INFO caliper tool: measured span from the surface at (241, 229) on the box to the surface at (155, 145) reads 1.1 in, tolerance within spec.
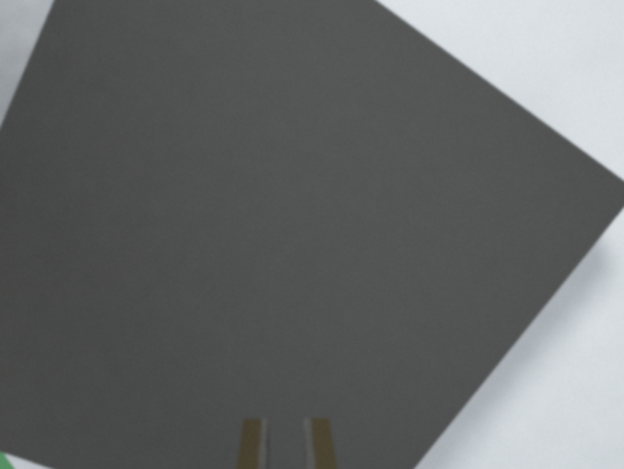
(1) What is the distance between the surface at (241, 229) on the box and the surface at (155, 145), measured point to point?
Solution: It comes to 1.1 in.
